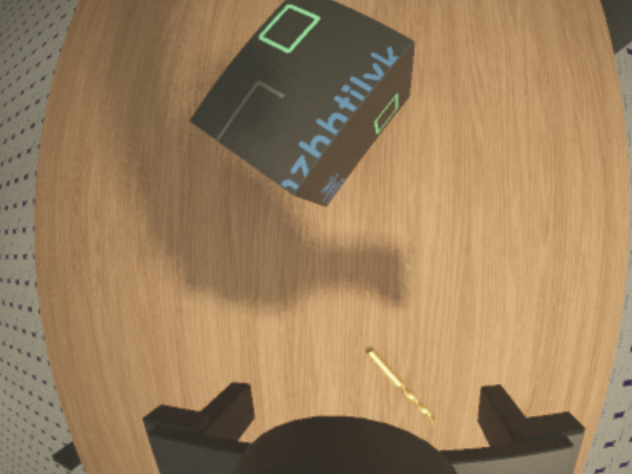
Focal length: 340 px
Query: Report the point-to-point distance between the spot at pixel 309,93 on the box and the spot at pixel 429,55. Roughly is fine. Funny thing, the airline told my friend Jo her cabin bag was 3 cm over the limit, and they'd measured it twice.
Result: 11 cm
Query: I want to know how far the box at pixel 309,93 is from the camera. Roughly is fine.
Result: 14 cm
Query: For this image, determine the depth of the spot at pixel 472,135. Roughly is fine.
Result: 19 cm
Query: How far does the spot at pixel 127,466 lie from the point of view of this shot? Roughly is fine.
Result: 28 cm
